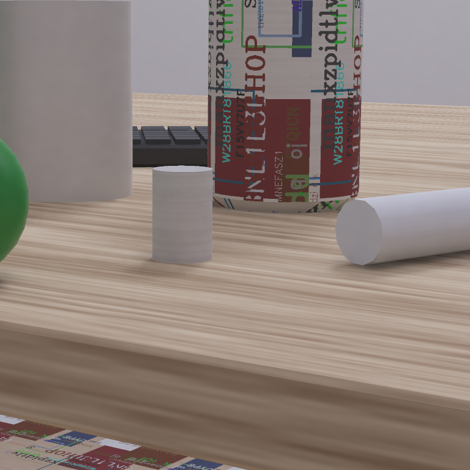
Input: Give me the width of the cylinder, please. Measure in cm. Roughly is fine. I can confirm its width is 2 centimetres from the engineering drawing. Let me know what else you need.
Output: 2 centimetres
